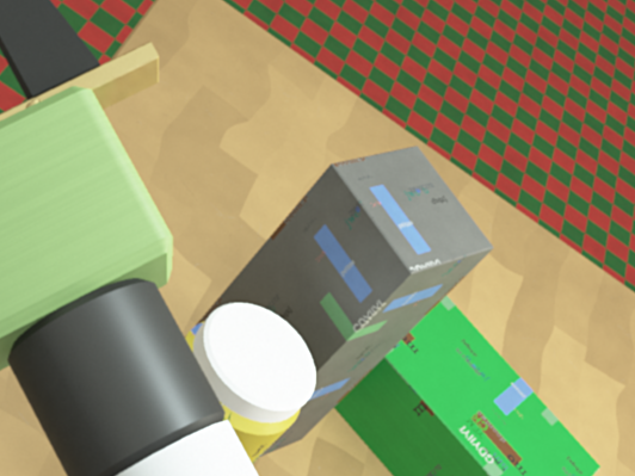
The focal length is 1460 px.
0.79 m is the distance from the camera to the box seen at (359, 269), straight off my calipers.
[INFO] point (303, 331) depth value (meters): 0.825
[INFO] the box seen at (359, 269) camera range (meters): 0.79
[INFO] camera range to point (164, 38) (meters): 1.145
